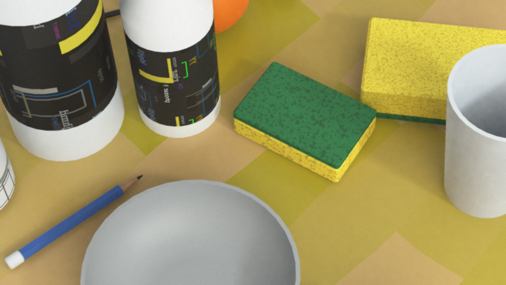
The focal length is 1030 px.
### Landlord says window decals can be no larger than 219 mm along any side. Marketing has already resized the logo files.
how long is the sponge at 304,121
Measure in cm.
9.5 centimeters

